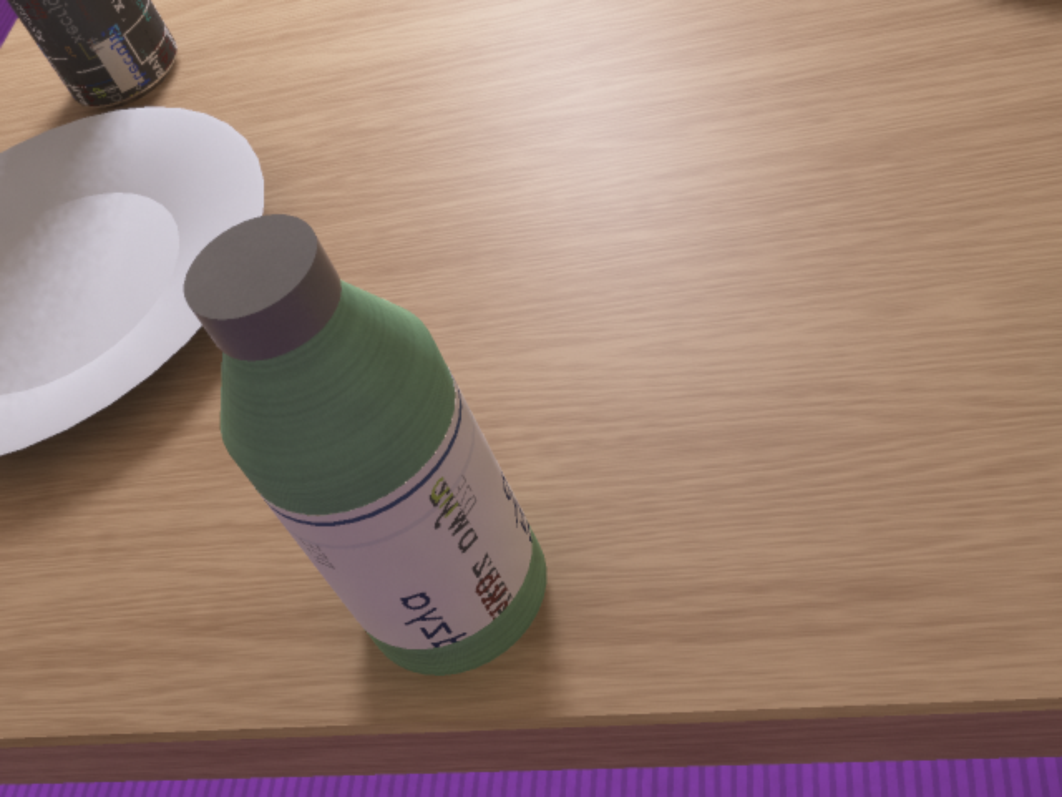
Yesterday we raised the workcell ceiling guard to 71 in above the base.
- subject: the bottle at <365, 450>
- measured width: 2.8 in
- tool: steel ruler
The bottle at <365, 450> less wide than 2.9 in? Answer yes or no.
Yes.

